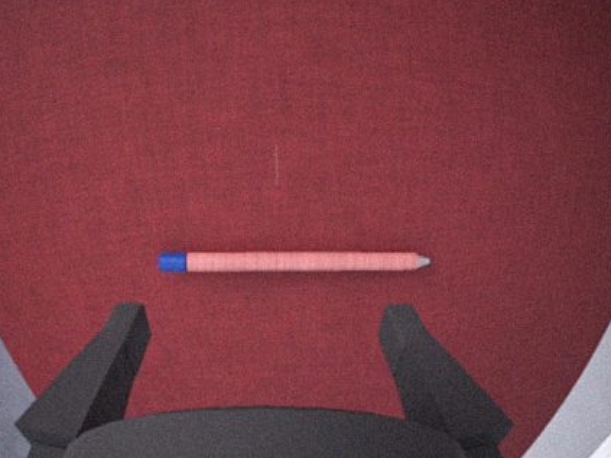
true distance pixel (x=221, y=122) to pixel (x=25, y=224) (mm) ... 110
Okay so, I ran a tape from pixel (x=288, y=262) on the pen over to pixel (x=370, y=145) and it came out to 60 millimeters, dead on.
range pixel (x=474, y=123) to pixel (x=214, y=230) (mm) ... 126
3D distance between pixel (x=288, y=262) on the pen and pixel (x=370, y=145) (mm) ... 60
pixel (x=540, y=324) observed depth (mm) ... 211
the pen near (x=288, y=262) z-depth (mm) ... 147
